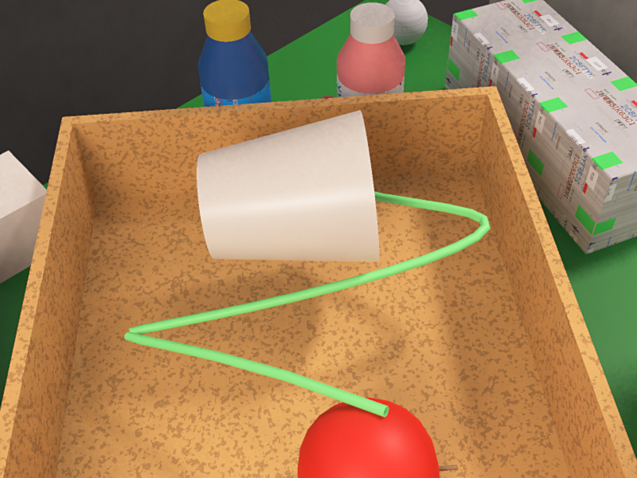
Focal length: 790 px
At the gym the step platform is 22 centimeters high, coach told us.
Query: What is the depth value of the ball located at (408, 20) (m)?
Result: 0.682
